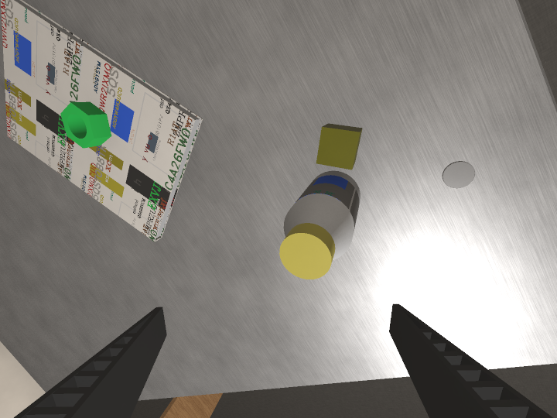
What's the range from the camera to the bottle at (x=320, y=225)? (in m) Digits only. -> 0.156
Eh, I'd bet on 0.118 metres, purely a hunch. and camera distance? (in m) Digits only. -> 0.156
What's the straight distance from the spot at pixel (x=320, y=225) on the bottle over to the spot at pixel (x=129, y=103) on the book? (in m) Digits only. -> 0.23
